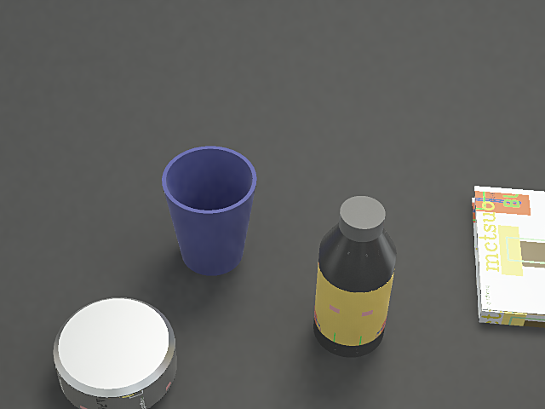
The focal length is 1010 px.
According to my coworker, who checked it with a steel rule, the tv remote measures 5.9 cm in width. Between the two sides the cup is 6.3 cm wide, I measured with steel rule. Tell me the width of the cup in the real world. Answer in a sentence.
The true width of the cup is 6.3 cm.
